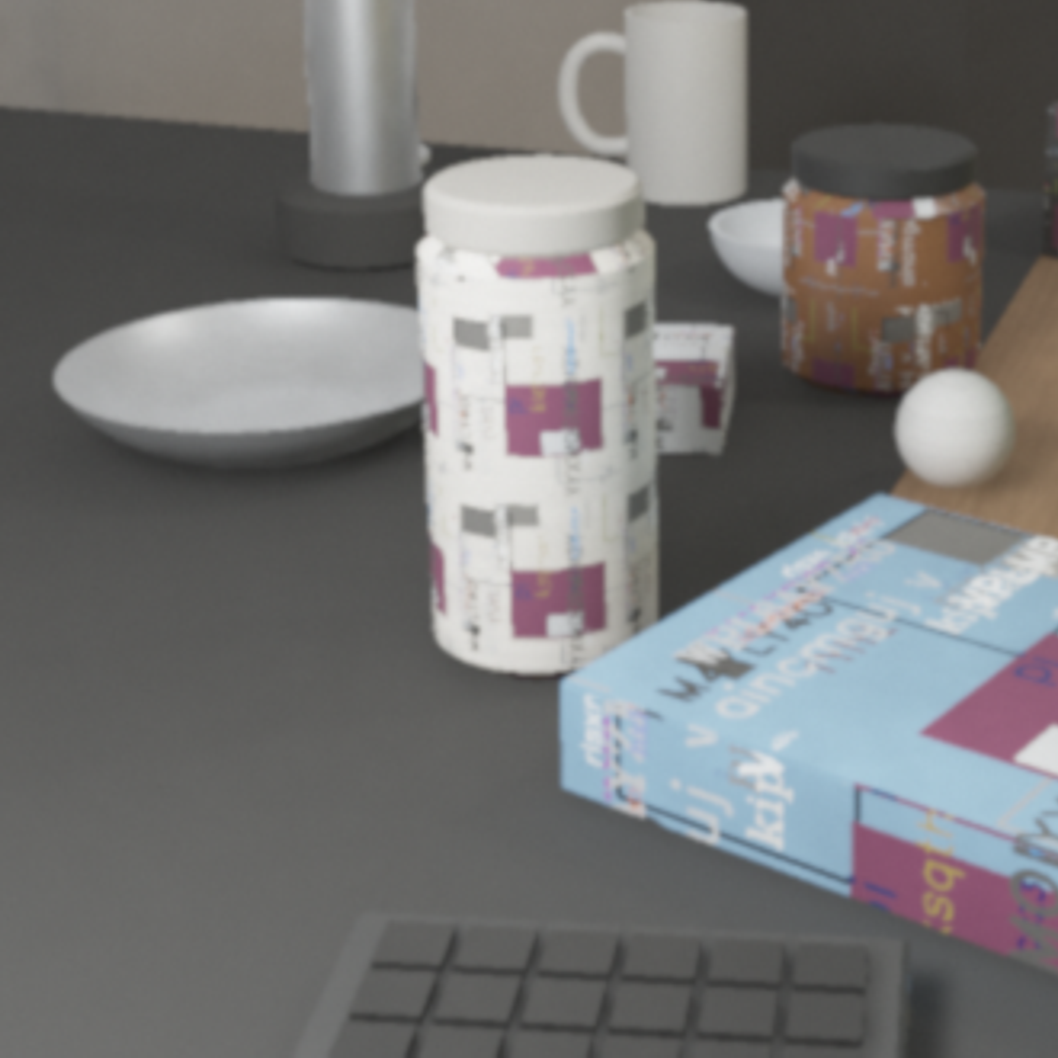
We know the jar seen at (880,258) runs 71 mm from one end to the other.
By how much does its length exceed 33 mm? 38 mm
